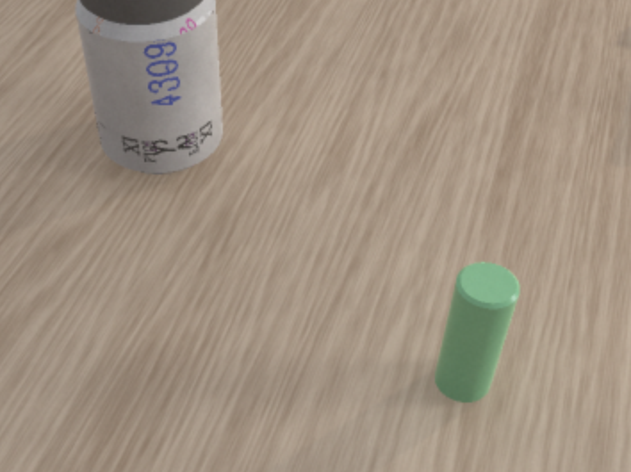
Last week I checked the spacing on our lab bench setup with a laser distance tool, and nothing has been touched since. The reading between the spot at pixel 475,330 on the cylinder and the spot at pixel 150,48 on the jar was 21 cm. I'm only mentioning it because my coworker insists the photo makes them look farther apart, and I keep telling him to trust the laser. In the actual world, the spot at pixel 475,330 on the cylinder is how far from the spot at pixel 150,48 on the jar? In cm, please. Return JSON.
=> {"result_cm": 21}
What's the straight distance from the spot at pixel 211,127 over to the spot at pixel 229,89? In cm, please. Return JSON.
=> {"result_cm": 7.5}
